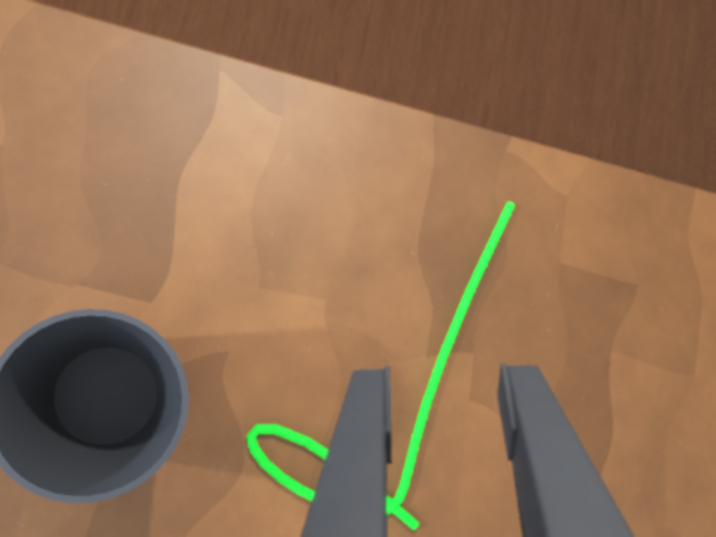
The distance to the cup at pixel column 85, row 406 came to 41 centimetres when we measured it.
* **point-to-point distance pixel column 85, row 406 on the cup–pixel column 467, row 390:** 23 centimetres.
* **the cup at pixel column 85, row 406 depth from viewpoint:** 41 centimetres.
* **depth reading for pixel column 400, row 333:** 46 centimetres.
